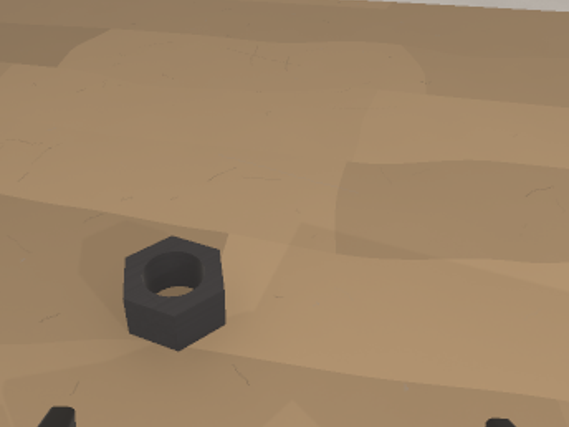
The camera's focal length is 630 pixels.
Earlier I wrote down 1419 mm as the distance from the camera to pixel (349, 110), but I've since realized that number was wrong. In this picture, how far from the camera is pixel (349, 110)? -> 257 mm
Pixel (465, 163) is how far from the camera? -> 230 mm
